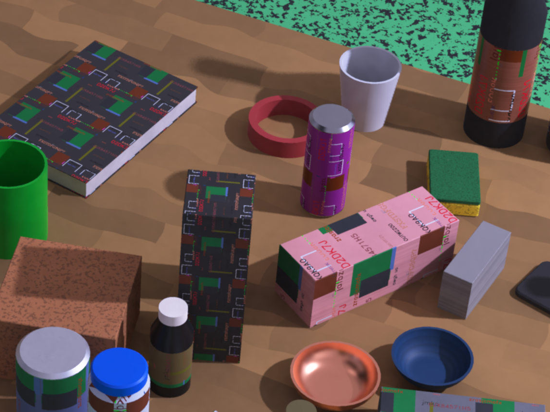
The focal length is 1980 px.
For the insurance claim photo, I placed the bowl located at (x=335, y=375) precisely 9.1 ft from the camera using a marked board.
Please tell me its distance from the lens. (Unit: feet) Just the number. 9.1
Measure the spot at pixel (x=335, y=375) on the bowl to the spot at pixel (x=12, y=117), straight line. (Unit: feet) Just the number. 2.3
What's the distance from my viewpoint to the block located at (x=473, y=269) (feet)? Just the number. 9.4
